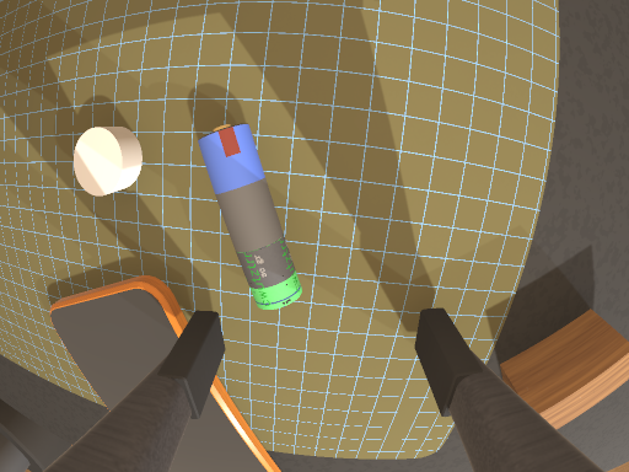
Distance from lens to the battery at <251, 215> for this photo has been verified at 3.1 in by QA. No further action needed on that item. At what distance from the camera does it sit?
3.1 in

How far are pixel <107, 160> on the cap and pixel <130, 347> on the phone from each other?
2.8 in

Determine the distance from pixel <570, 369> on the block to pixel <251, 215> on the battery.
4.8 in

